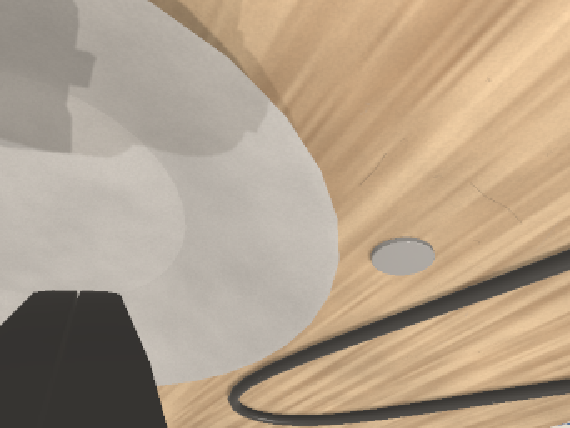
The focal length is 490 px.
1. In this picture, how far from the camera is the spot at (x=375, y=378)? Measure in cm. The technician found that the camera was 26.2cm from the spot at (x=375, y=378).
26.2cm
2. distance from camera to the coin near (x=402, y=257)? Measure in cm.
17.9cm
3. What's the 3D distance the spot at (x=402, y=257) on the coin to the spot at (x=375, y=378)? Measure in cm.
10.4cm
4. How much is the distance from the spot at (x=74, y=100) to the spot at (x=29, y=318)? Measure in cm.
6.1cm
